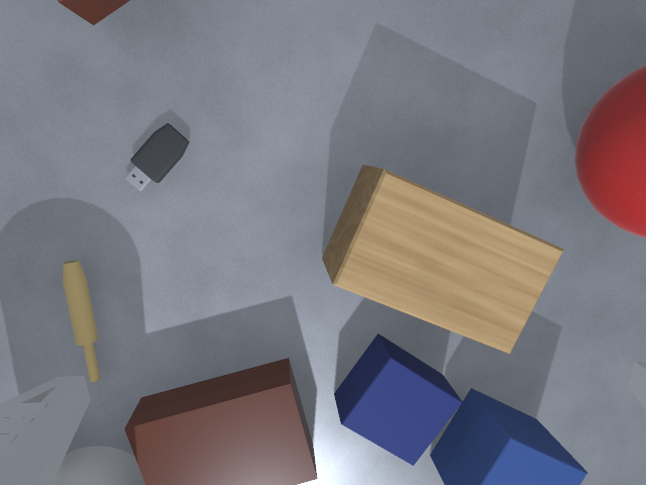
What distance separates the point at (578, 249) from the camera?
Its depth is about 210 millimeters.
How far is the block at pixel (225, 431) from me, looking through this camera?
It's 186 millimeters away.
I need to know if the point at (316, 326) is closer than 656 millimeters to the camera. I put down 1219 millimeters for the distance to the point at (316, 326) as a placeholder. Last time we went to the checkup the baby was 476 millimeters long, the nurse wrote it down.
Yes
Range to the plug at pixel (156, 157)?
The depth is 179 millimeters.
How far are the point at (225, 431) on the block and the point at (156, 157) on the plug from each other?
Roughly 111 millimeters in a straight line.
